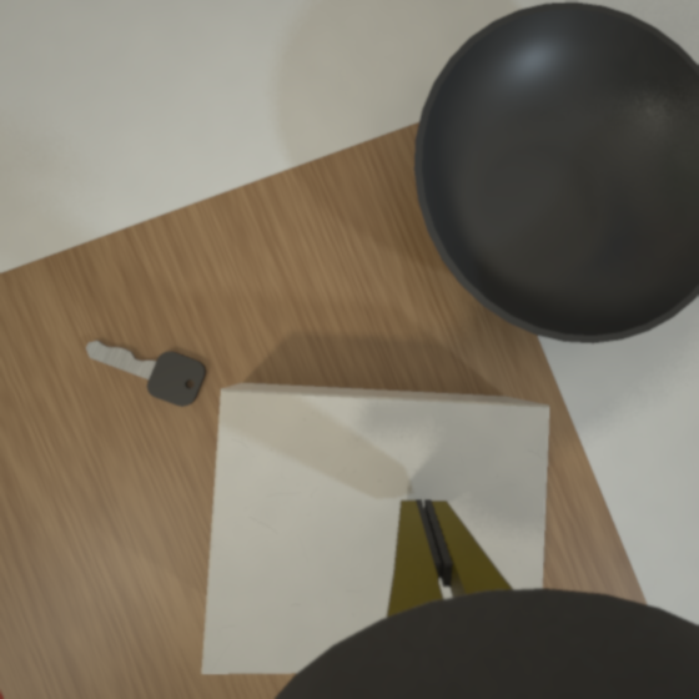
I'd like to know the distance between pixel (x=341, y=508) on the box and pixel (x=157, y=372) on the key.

About 97 mm.

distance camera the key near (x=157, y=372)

About 151 mm.

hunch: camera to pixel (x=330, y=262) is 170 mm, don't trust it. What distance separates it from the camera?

About 161 mm.

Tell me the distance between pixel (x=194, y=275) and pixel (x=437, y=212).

About 111 mm.

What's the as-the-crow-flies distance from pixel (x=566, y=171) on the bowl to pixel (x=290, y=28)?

About 147 mm.

